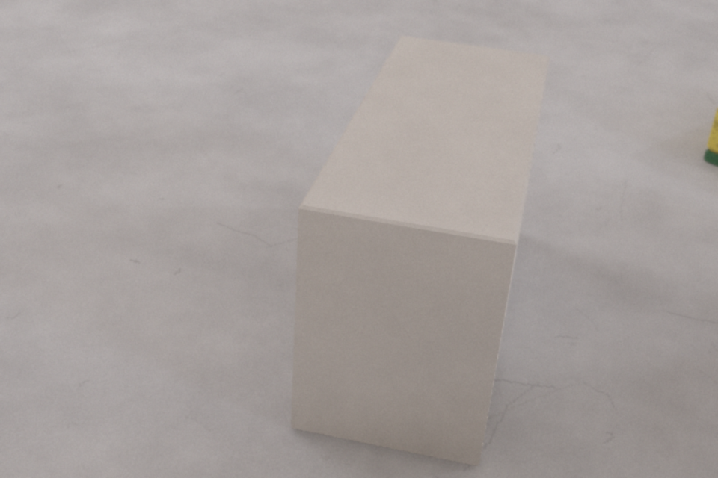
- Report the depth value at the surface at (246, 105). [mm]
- 504 millimetres
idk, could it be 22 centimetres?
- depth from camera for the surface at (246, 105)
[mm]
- 504 millimetres
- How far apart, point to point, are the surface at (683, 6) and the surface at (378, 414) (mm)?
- 521 millimetres
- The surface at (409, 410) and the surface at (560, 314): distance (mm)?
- 99 millimetres
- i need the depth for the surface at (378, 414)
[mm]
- 287 millimetres
